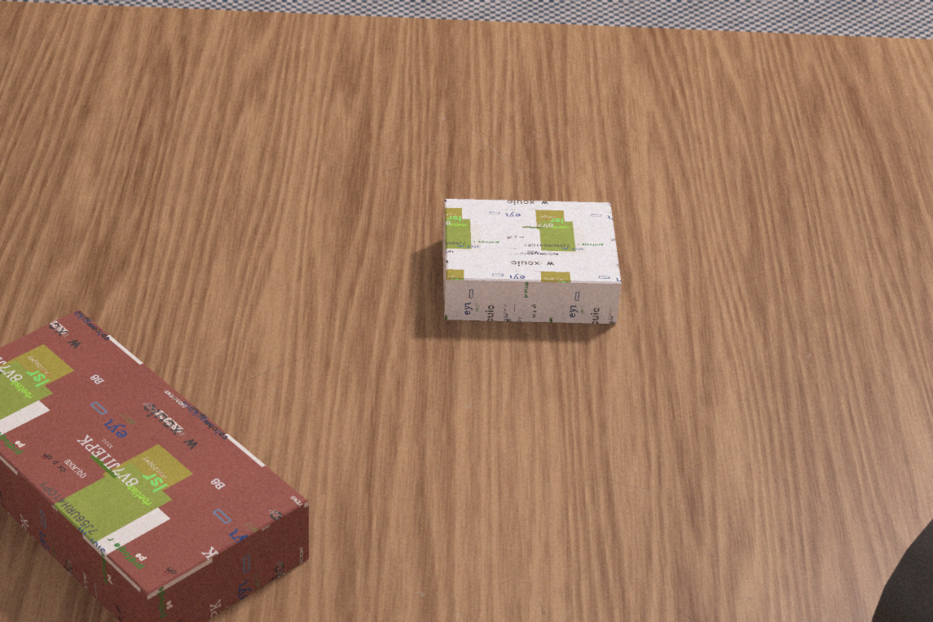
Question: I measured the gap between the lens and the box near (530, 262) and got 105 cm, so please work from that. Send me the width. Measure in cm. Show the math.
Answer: Depth = 105.0 cm (as stated)
Edge pixels: (443, 259), (618, 263)
Size in the image = √((618 − 443)² + (263 − 259)²) = 175 px
Focal length ≈ 1960 px
True size = depth × size in the image / focal length = 105.0 × 175 / 1960 = 9.4 cm
